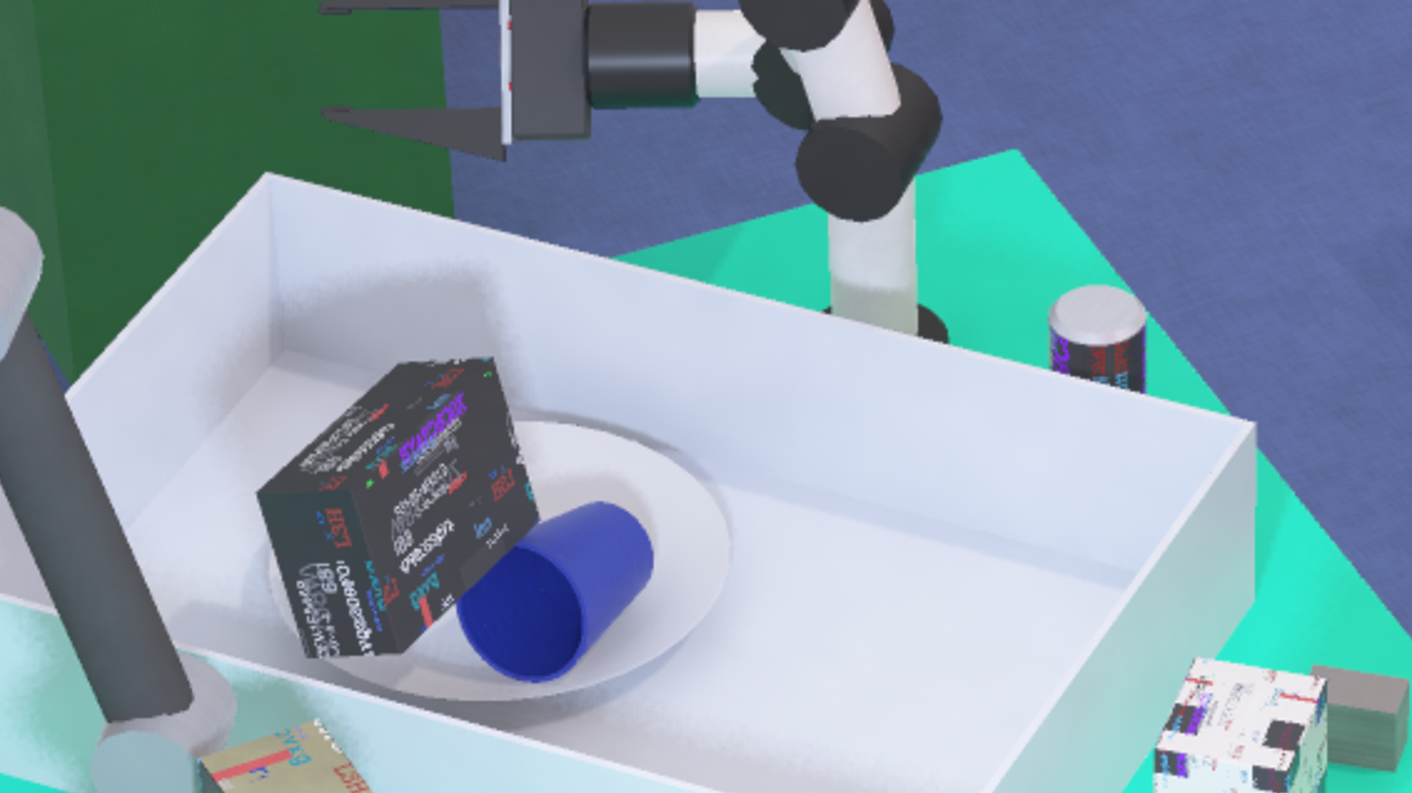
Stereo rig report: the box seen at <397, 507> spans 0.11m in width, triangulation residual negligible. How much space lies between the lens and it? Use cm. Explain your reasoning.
True size = 11.0 cm (as stated)
Opposite edges: (327, 427), (469, 584)
Size in pixels = sqrt((469 - 327)^2 + (584 - 427)^2) = 212 px
Focal length ≈ 8020 px
Depth = focal length * true size / size in pixels = 8020 * 11.0 / 212 = 416.1 cm
